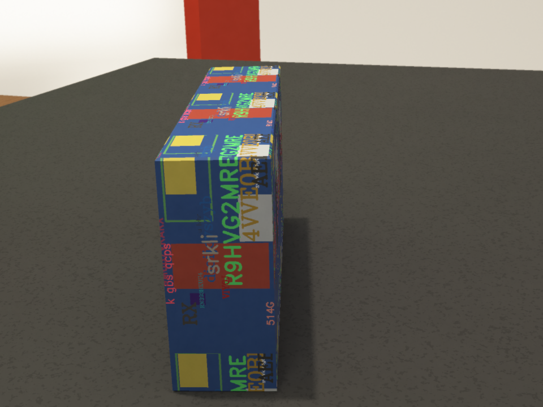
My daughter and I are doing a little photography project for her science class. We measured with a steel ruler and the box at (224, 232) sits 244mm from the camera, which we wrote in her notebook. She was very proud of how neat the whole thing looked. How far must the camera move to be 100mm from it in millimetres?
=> 144mm.
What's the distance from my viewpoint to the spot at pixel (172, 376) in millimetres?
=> 263mm.
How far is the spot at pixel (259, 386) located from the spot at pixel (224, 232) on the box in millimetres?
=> 57mm.
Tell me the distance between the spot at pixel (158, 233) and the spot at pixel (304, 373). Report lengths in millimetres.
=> 156mm.
